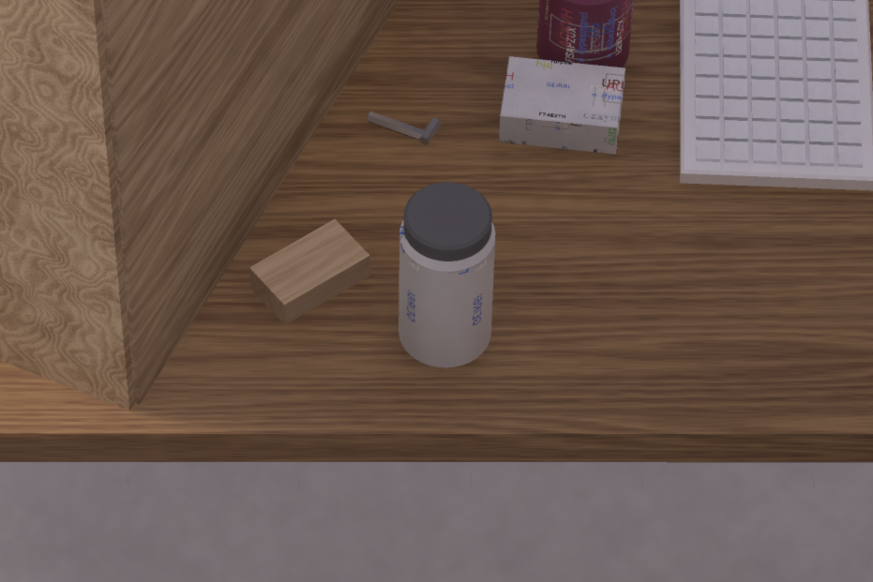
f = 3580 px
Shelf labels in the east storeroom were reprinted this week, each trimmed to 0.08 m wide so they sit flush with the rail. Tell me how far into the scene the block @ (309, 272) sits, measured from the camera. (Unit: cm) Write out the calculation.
Real span ≈ 4.4 cm
Edges: (293, 243), (327, 300)
Apparent span = √((327 - 293)² + (300 - 243)²) = 66 px
Depth = focal length · real span / apparent span = 3580 · 4.4 / 66 = 238.7 cm
